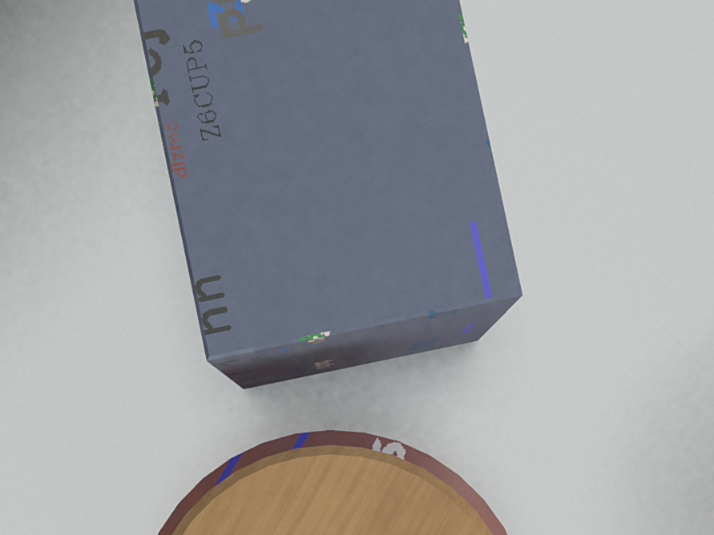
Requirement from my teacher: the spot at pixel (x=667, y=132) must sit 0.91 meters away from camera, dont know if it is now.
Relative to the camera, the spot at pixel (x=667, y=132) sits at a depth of 0.67 meters.
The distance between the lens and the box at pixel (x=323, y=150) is 0.49 meters.
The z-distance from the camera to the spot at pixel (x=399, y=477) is 0.51 meters.
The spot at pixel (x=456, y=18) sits 0.49 meters from the camera.
